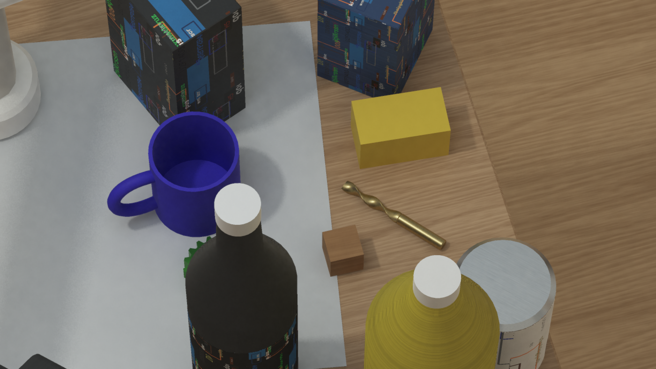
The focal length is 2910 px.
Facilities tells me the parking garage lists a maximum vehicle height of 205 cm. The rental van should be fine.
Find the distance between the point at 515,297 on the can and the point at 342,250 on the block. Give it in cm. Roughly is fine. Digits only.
17
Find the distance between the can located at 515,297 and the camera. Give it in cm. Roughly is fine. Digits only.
205
